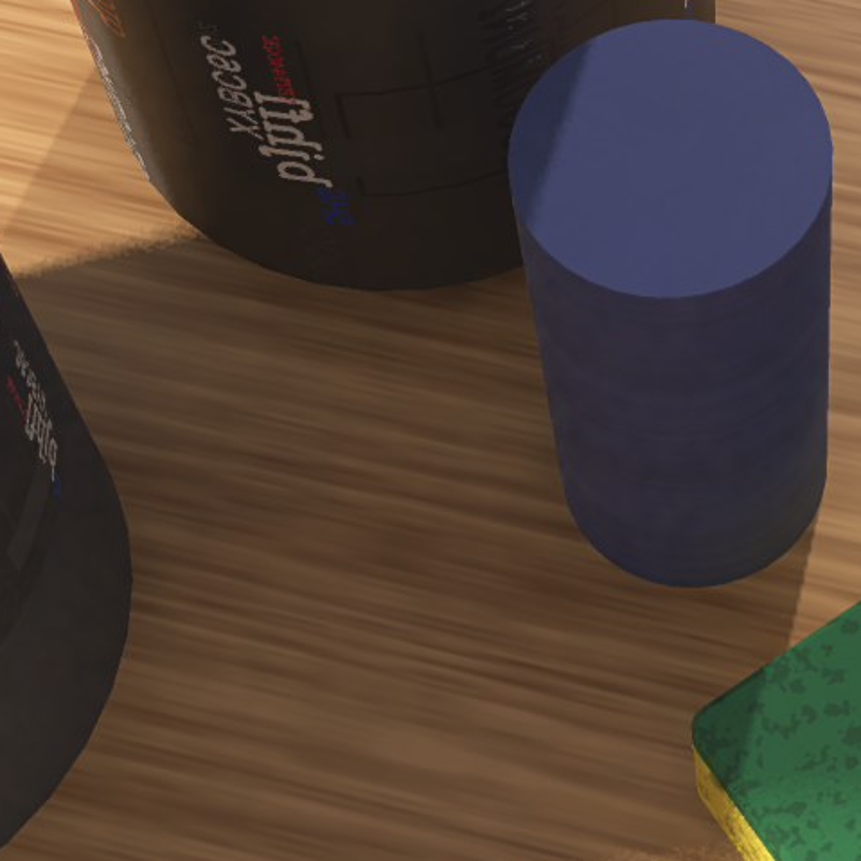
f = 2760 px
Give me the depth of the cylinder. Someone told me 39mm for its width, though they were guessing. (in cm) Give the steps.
Actual span ≈ 3.5 cm
Endpoints: (531, 303), (829, 303)
Span in pixels = 829 - 531 = 298 px
Depth = focal length * actual span / span in pixels = 2760 * 3.5 / 298 = 32.4 cm
